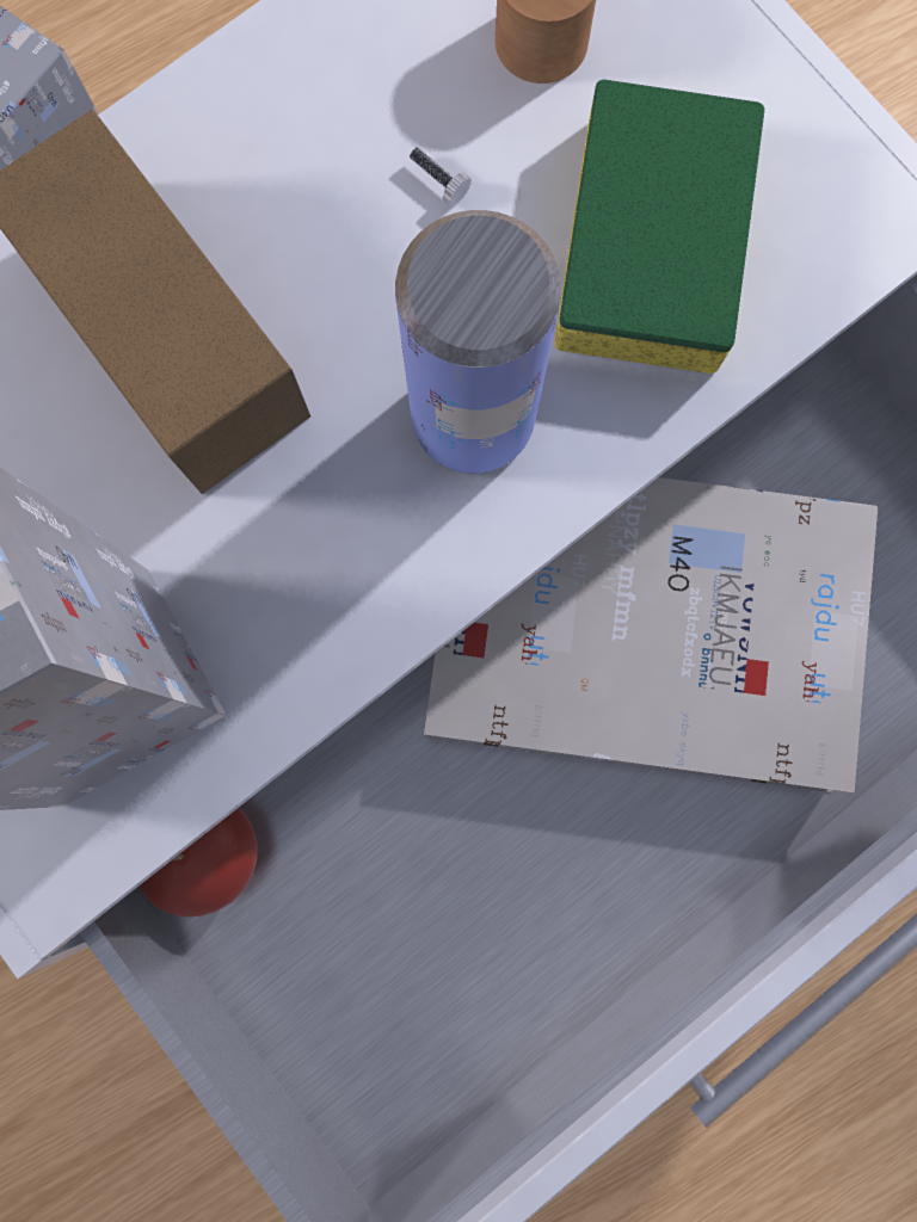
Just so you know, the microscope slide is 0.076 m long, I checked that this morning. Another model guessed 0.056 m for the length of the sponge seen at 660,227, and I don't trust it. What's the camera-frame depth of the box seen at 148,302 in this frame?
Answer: 0.441 m
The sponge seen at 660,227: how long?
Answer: 0.115 m
